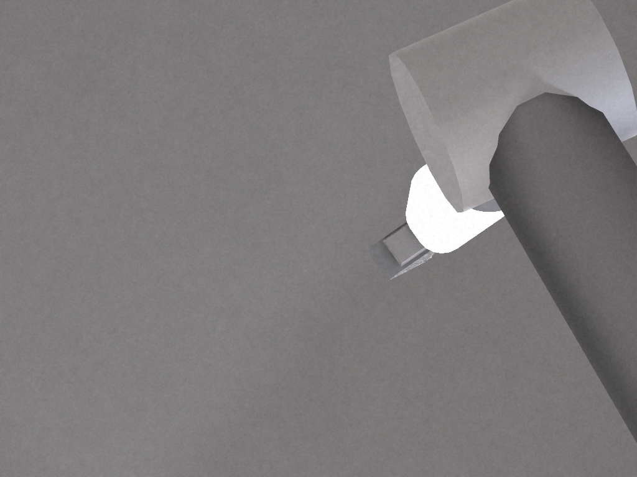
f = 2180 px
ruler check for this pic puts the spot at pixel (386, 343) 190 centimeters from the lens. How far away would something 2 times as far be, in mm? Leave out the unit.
3800
